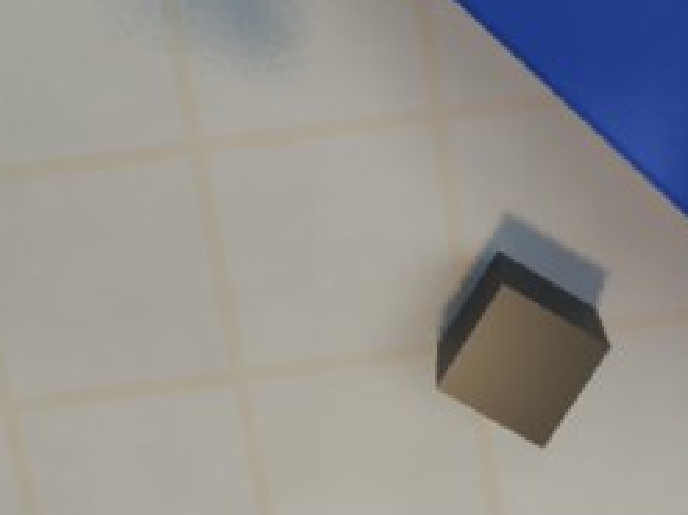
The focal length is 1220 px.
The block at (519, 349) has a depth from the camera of 25.9 cm.
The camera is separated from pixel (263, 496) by 30.3 cm.
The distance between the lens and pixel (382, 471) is 29.9 cm.
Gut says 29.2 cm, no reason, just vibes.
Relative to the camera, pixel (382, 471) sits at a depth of 29.9 cm.
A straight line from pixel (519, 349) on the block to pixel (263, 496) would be 8.1 cm long.
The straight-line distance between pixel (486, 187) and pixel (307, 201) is 4.1 cm.
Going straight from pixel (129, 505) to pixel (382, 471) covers 6.2 cm.
